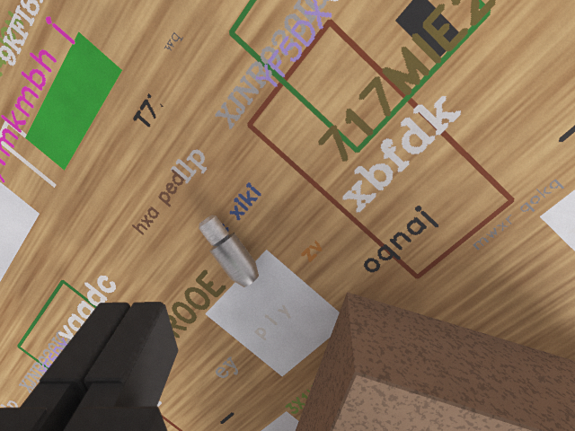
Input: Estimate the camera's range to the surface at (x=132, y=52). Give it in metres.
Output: It's about 0.14 m away.
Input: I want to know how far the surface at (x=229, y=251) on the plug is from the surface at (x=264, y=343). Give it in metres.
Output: About 0.067 m, straight-line.
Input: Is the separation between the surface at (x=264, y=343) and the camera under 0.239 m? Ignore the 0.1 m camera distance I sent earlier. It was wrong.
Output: yes
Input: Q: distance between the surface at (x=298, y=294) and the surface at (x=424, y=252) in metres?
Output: I get 0.068 m.
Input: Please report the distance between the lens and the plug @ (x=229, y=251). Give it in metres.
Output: About 0.147 m from the camera.
